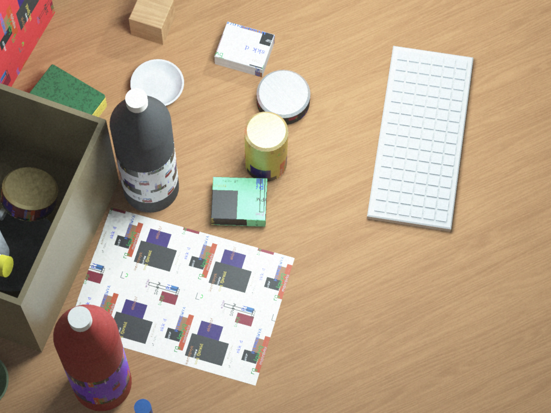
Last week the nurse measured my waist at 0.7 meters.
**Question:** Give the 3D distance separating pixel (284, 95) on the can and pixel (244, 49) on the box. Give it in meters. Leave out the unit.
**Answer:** 0.11

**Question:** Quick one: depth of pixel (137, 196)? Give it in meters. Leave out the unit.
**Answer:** 2.3

